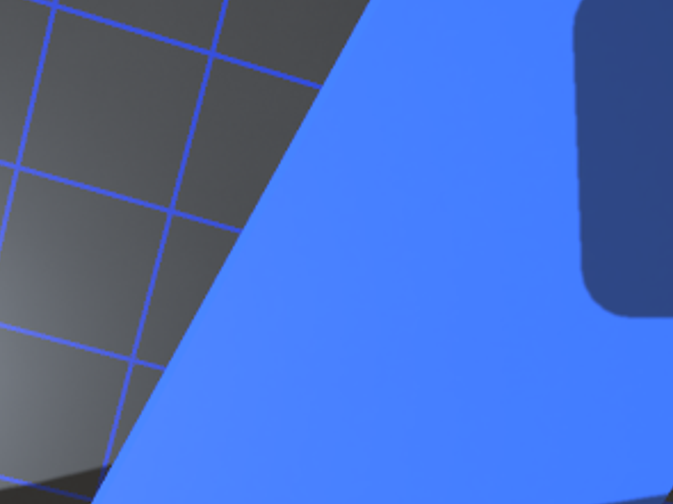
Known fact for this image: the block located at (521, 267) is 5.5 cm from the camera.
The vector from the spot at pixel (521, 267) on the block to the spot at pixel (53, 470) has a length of 9 cm.
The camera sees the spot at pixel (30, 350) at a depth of 10.2 cm.
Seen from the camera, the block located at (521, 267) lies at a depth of 5.5 cm.
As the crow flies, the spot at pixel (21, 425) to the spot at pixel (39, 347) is 1.5 cm.
